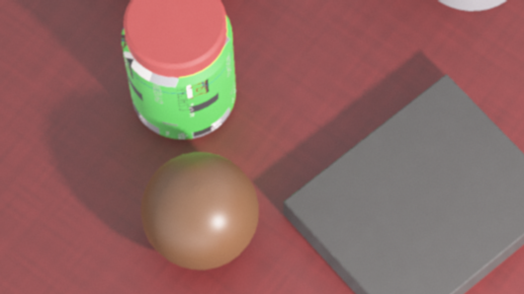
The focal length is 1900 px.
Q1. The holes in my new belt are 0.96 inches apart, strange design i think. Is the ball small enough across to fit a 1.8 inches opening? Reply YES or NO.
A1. NO

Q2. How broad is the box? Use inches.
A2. 5.1 inches

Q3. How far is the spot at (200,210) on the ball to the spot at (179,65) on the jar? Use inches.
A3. 3.2 inches

